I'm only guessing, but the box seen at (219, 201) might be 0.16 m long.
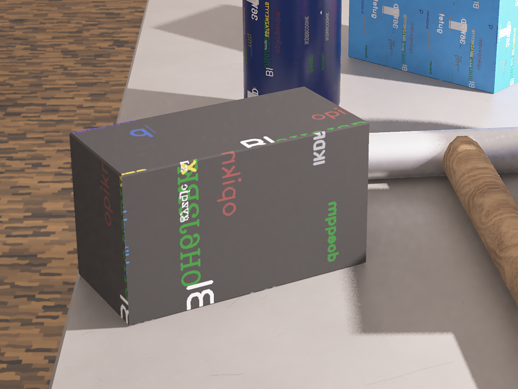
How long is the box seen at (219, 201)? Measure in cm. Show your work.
Distance from the camera ≈ 69.3 cm
Edge pixels: (76, 234), (368, 176)
Size in the image = √((368 - 76)² + (234 - 176)²) = 298 px
Focal length ≈ 1410 px
True size = distance from the camera · size in the image / focal length = 69.3 · 298 / 1410 = 14.6 cm
